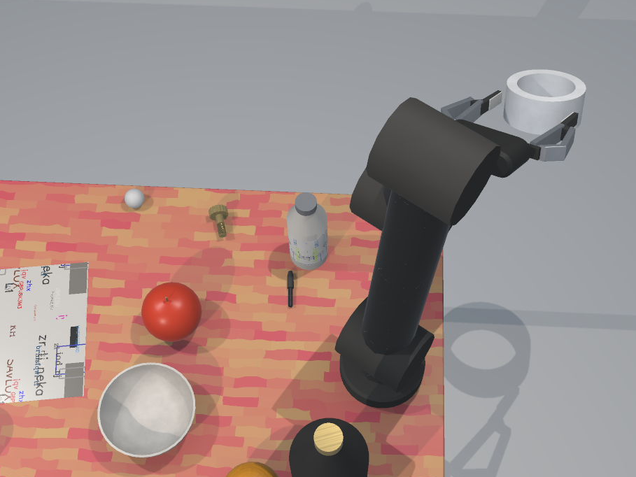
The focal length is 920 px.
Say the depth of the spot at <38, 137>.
87.6 in
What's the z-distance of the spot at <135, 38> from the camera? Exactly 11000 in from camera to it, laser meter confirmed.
It looks closer to 93 in, so I'd double-check that 11000 in.
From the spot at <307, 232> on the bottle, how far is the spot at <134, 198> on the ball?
11.8 in
